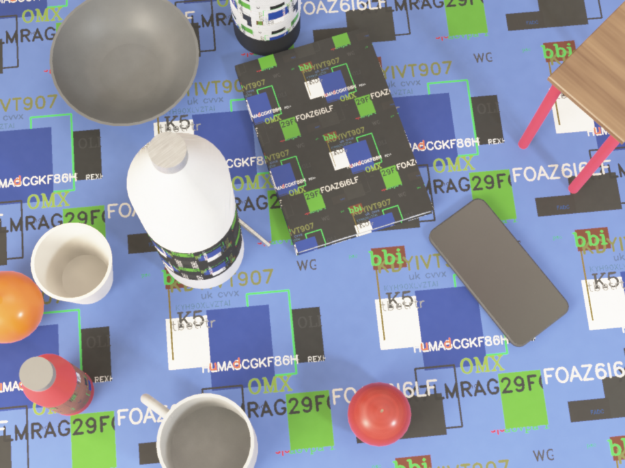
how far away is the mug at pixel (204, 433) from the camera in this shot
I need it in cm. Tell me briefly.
Maybe 105.9 centimeters.
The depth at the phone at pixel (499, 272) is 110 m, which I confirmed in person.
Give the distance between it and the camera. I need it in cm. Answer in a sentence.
About 110.3 centimeters, going by the photo. Is 110 m a typo?
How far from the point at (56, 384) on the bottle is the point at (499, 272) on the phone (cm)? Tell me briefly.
Approximately 46.7 centimeters.
